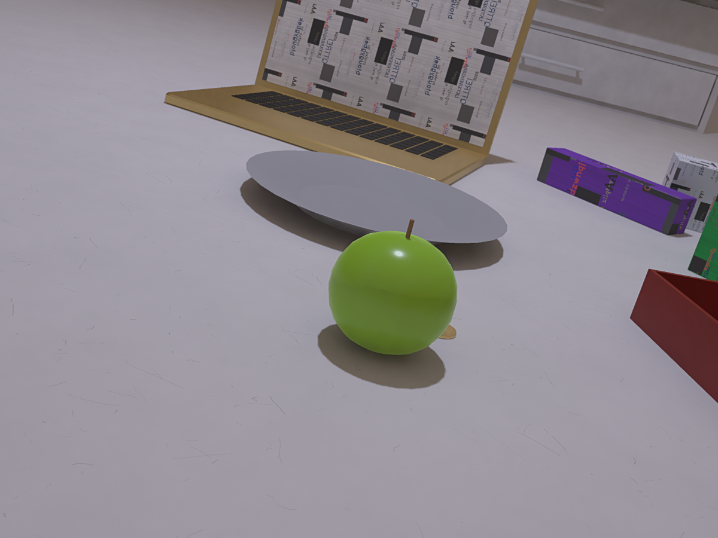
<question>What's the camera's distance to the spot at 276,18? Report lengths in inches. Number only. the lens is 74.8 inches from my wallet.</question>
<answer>43.7</answer>
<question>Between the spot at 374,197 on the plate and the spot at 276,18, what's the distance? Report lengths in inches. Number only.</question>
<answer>18.2</answer>
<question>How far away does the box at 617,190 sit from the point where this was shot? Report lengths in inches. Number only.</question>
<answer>37.6</answer>
